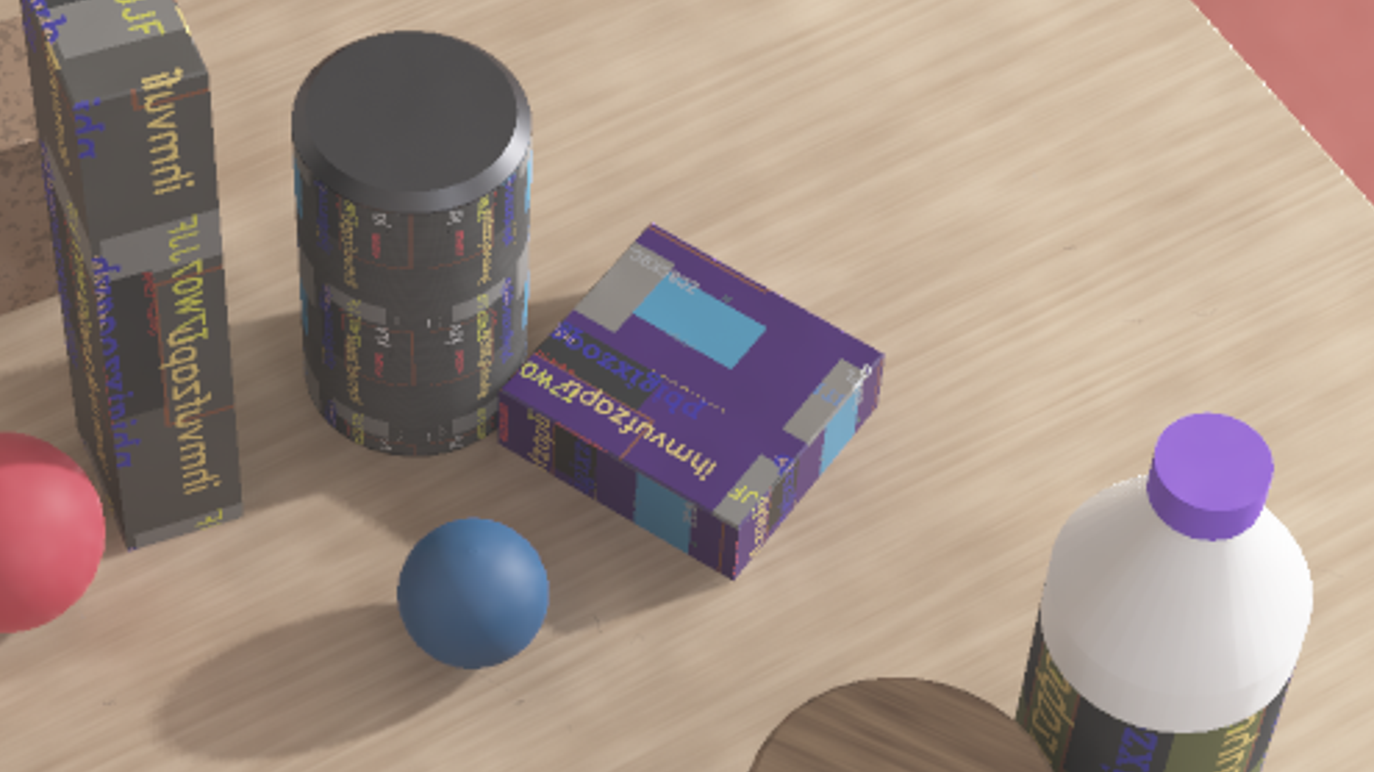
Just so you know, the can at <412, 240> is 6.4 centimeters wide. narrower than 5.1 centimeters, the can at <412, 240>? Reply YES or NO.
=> NO
